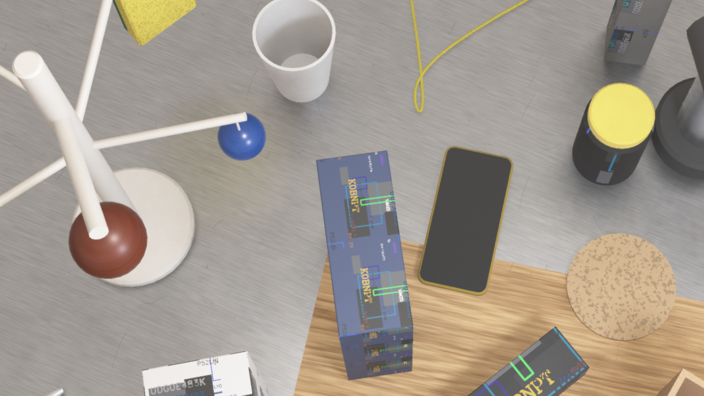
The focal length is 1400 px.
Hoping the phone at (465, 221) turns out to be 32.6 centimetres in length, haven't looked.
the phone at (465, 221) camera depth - 134.8 centimetres
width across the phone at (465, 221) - 6.8 centimetres
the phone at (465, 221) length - 14.1 centimetres
